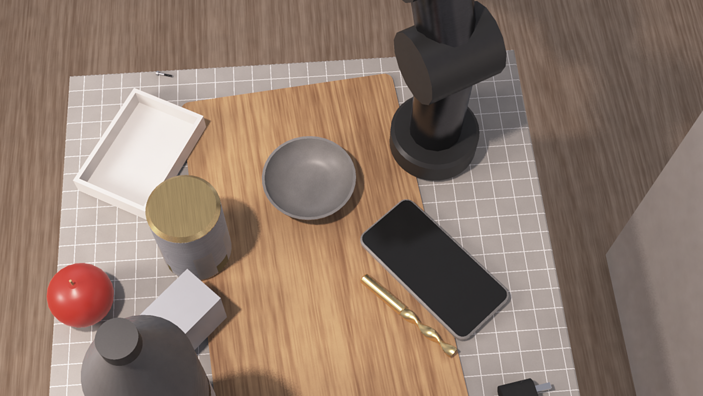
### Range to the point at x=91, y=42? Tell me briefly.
Approximately 200.9 cm.

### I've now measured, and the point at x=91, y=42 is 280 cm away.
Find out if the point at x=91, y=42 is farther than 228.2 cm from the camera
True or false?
true

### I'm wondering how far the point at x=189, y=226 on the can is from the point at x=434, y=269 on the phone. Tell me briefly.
37.3 cm

